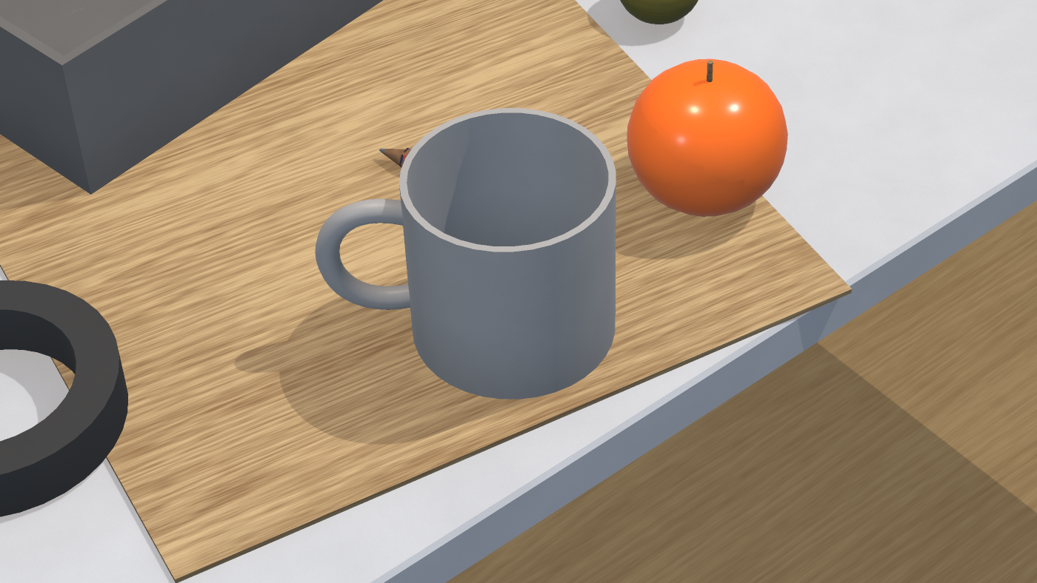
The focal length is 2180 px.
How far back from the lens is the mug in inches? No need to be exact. approximately 34 inches
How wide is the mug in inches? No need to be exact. approximately 5 inches
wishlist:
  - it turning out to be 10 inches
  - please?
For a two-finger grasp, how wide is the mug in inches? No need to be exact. approximately 5 inches
